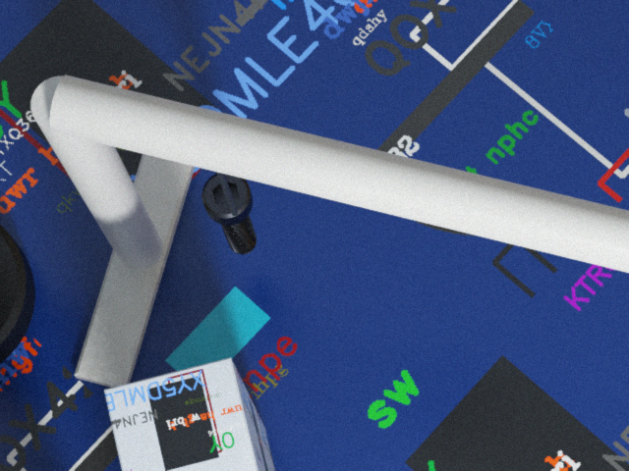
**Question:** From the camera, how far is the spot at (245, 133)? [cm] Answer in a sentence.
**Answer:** Relative to the camera, the spot at (245, 133) sits at a depth of 86.9 cm.

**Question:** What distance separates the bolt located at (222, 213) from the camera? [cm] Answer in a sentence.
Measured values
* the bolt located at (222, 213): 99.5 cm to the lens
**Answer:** The bolt located at (222, 213) has a depth from the camera of 99.5 cm.

